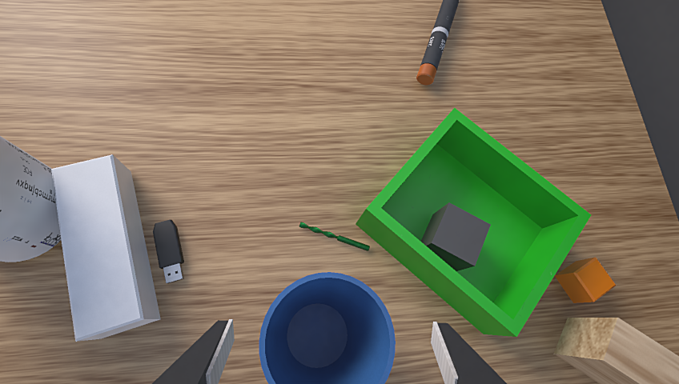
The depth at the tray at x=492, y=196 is 341 mm.
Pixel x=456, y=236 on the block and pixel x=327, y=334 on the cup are 121 mm apart.
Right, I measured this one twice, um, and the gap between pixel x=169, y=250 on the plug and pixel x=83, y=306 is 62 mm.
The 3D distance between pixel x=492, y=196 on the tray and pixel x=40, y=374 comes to 359 mm.
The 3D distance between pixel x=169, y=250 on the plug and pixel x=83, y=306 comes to 62 mm.
